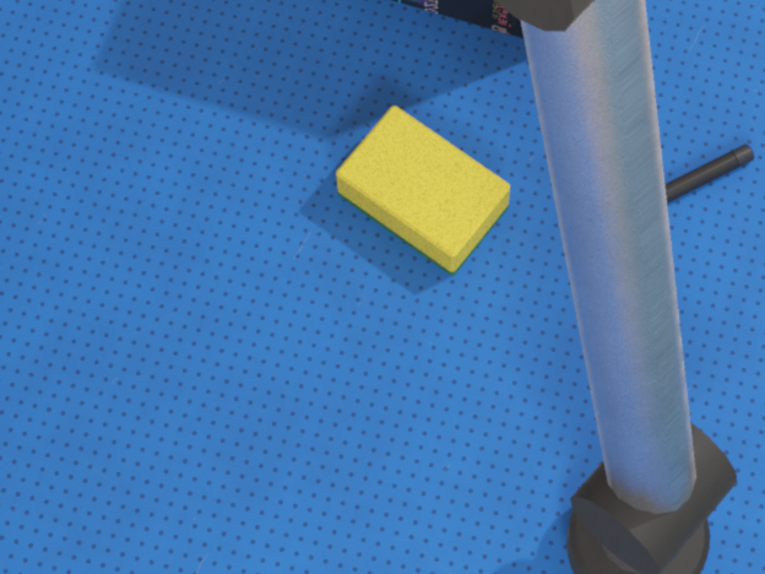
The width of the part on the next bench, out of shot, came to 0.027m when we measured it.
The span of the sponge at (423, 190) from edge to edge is 0.07m.
